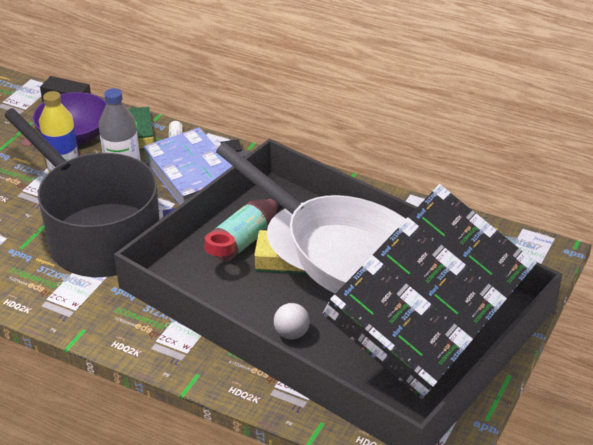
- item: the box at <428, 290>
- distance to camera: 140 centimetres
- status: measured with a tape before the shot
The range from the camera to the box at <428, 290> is 140 centimetres.
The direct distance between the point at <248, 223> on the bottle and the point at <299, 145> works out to 59 centimetres.
